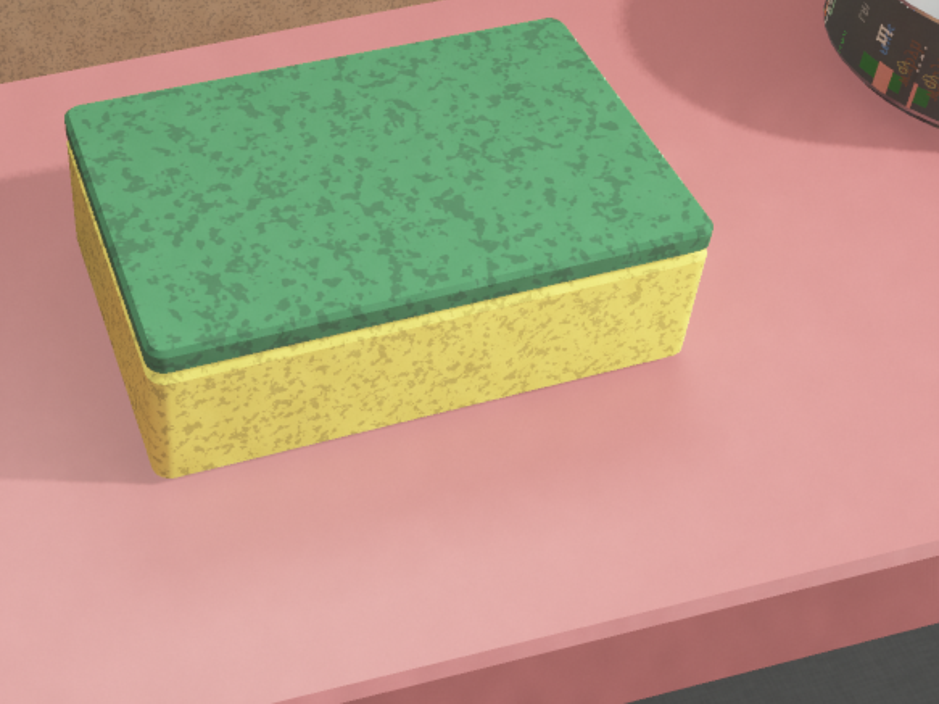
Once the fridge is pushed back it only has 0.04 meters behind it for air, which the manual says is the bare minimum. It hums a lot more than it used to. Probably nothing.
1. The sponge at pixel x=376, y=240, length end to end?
close to 0.118 meters
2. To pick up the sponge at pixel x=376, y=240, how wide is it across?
Maybe 0.08 meters.
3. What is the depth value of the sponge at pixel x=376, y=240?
0.305 meters or so.
